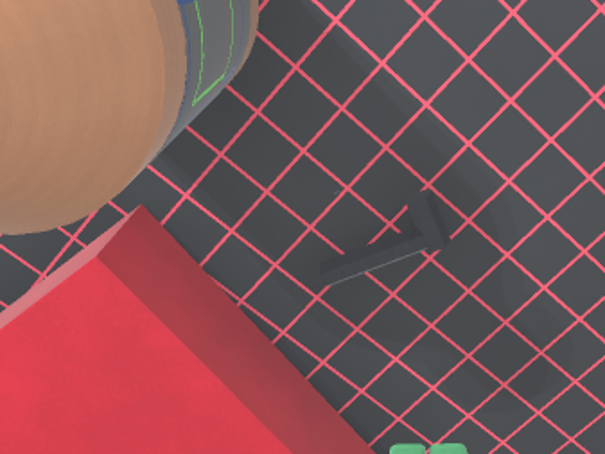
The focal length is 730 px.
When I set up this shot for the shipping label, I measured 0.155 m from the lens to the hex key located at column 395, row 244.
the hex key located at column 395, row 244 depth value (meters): 0.155
